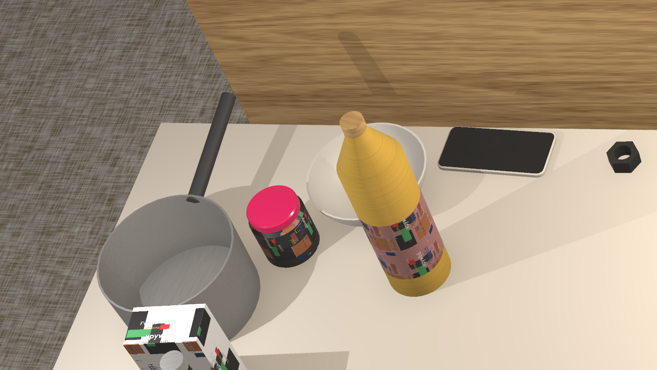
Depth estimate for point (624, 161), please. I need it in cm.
222 cm
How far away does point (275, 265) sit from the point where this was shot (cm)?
231 cm
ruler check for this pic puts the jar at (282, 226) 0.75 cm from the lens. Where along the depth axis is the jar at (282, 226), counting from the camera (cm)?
That 0.75 cm doesn't fit this picture. I'd estimate 224 cm.
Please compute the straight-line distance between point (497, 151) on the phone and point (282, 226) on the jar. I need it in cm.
32 cm
